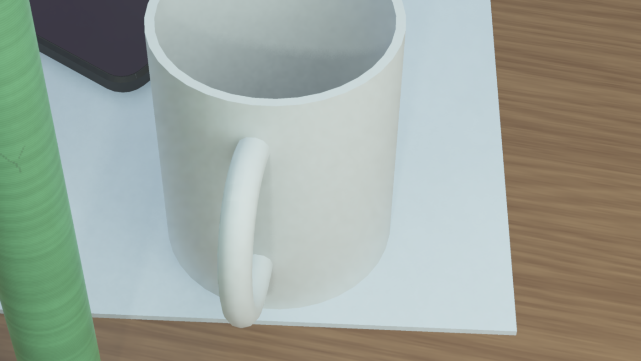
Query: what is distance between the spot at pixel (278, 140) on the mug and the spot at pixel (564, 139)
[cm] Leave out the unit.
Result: 15.9
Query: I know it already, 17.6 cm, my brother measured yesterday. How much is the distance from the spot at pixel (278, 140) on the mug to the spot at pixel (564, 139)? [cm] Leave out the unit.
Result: 17.6
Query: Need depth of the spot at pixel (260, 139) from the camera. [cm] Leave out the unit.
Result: 39.9
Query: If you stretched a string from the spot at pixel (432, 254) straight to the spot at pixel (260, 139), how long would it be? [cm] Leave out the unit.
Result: 11.2
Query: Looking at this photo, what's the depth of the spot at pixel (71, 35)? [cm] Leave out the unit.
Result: 55.6
